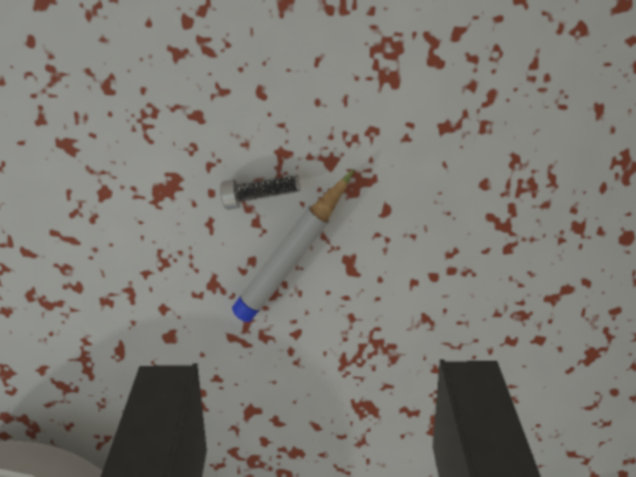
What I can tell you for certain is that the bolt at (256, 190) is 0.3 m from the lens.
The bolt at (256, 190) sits 0.3 m from the camera.
